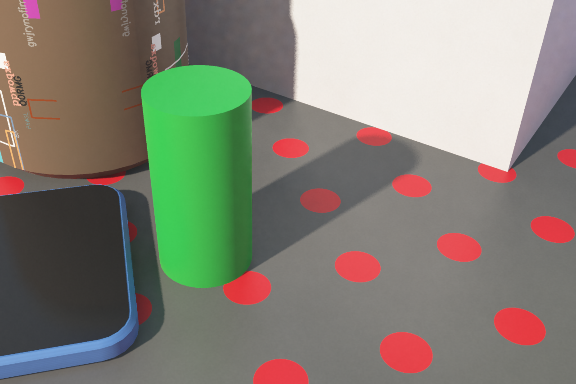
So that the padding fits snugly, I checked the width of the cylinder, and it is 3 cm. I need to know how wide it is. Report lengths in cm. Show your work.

Physical span = 3.0 cm (from the question)
Answer: 3.0 cm
